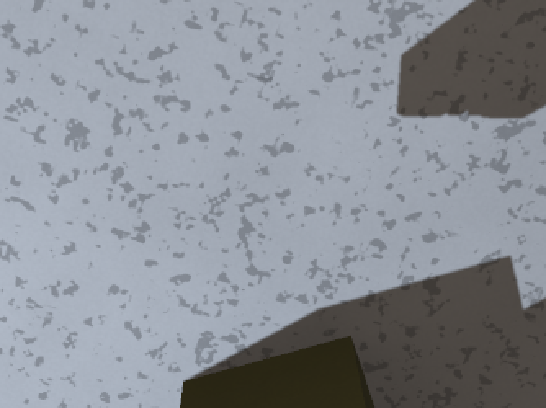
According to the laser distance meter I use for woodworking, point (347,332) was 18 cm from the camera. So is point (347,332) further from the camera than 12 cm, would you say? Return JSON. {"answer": true}
